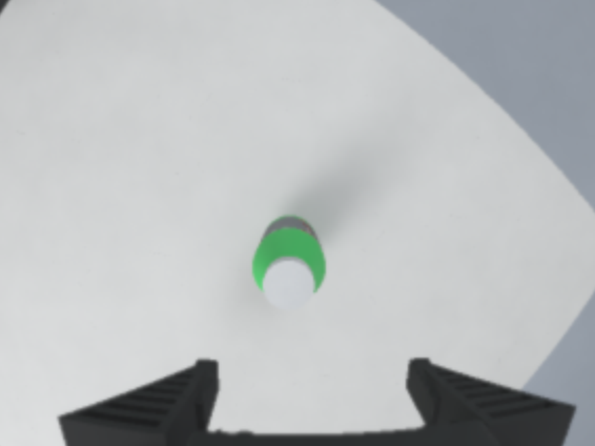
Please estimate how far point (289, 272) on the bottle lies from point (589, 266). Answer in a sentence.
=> The distance is about 15.2 inches.
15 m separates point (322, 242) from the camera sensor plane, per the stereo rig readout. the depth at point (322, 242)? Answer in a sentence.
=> 15 m can't be right. It looks like about 15 inches.
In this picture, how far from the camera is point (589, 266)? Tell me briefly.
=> Depth: 15.4 inches.
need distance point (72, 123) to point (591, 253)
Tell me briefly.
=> Around 23.5 inches, point to point.
